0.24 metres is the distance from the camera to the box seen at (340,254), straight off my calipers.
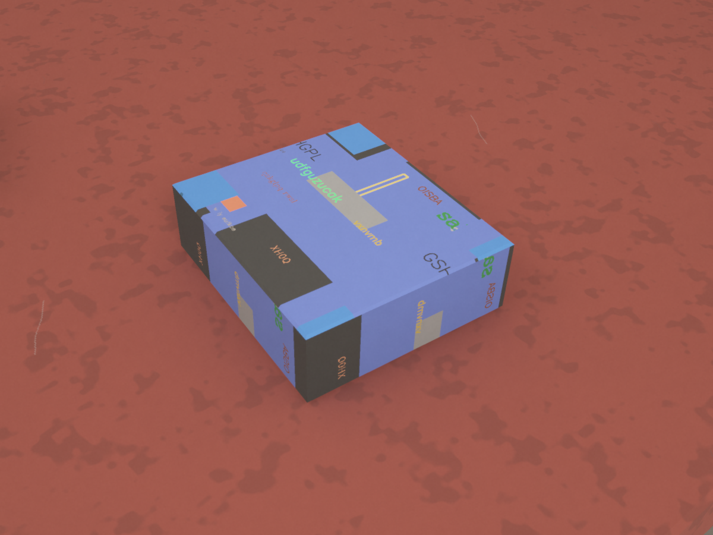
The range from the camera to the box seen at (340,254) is 0.24 metres.
